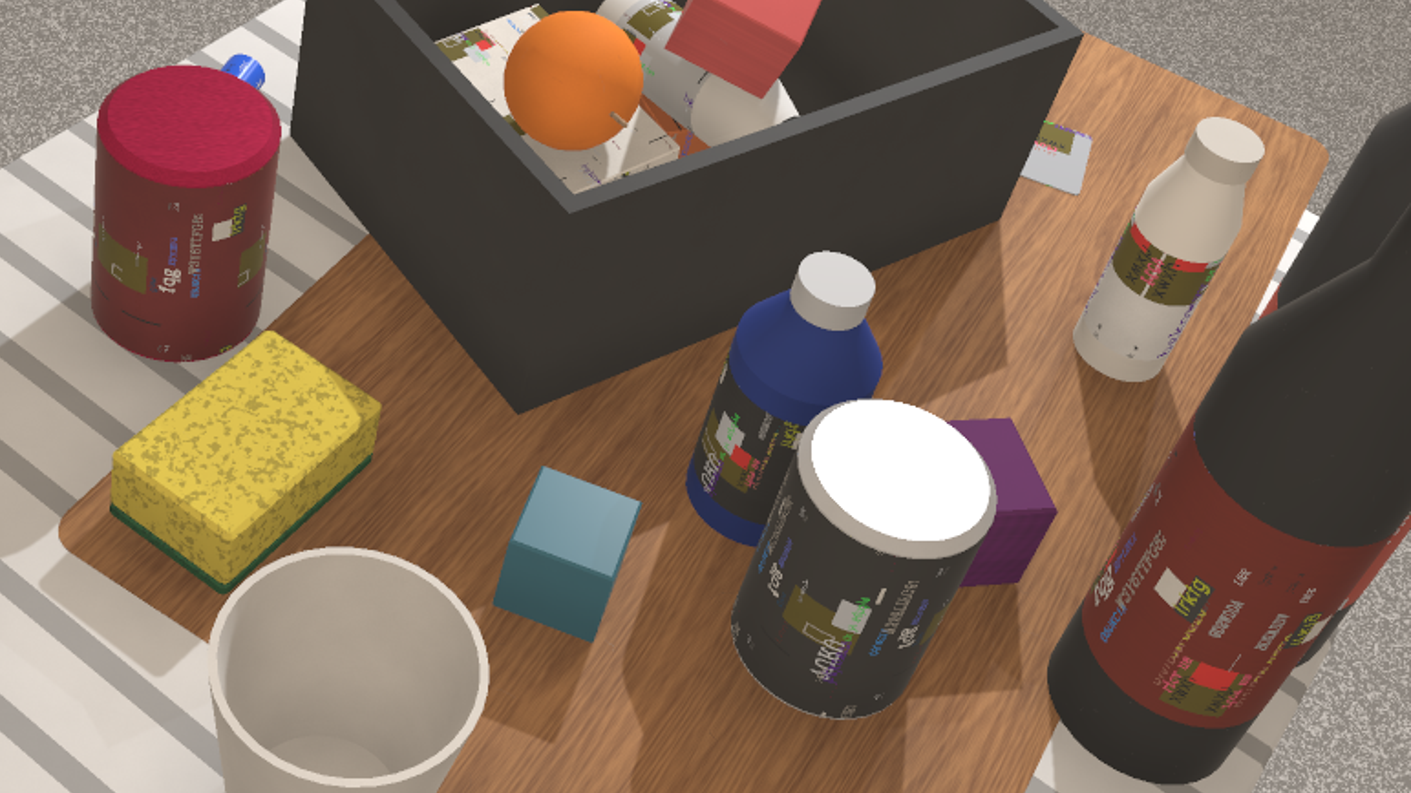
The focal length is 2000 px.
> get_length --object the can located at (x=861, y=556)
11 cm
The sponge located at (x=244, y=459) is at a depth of 68 cm.
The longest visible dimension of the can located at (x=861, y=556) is 11 cm.
